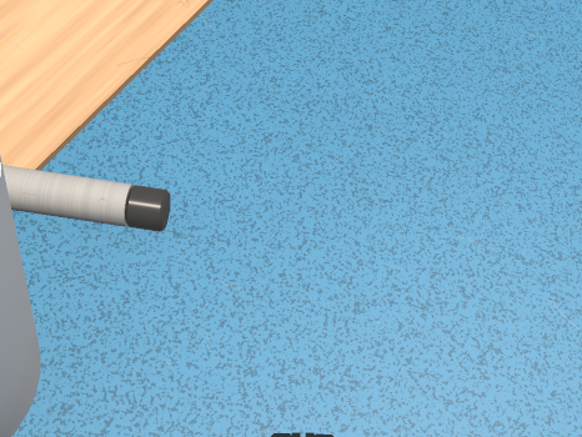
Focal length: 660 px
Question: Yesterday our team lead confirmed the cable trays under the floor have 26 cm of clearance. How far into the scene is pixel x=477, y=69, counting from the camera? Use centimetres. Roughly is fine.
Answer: 27 cm

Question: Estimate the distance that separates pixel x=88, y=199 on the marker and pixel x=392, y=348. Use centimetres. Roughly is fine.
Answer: 10 cm

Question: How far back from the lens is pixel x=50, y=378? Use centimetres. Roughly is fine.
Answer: 19 cm

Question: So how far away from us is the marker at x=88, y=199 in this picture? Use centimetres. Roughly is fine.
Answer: 20 cm

